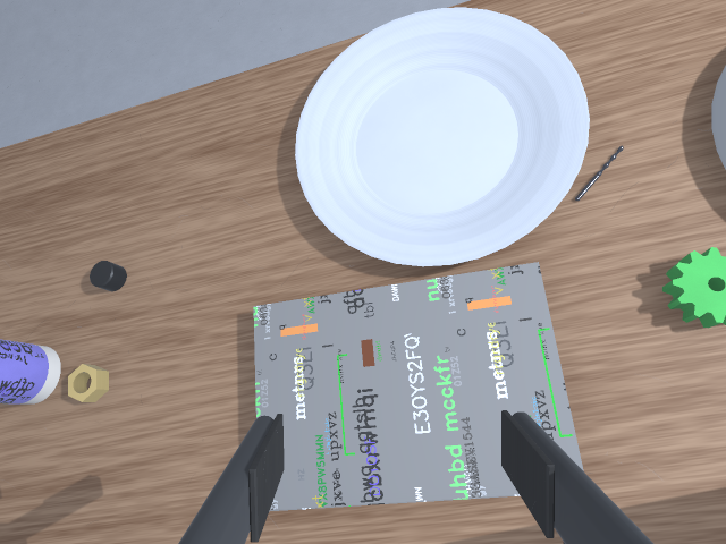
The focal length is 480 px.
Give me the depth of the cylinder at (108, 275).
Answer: 48.3 cm or so.
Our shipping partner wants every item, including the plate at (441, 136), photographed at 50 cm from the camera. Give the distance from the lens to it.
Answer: Somewhere near 45.7 cm.
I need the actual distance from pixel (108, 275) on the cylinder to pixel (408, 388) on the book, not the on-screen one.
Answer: About 32.3 cm apart.
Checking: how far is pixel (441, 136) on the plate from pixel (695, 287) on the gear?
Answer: Around 24.4 cm, point to point.
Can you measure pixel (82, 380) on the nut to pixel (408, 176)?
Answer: Around 37.8 cm, point to point.
